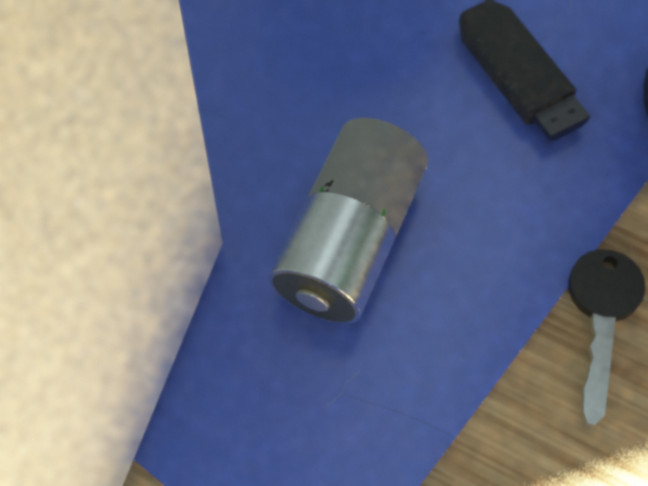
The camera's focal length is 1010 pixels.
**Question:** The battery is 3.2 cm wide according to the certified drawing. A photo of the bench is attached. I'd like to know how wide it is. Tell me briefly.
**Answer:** For the battery, the width is 3.2 cm.

